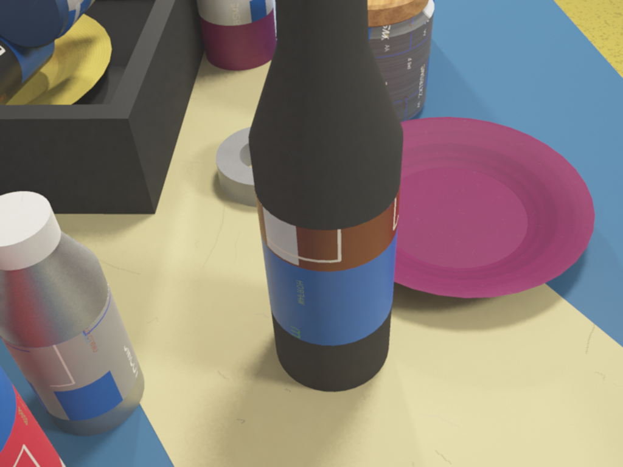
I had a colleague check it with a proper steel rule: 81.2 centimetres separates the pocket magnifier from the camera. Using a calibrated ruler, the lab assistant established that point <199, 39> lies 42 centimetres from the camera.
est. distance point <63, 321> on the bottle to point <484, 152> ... 21.9 centimetres
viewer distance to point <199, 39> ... 42 centimetres
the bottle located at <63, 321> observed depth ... 20.4 centimetres
